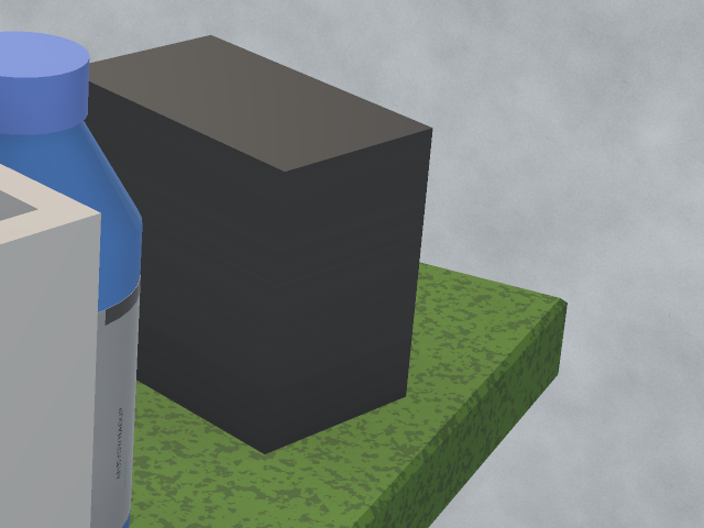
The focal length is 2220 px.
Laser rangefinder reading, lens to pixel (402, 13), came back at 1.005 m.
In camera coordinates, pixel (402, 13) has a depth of 1.005 m.
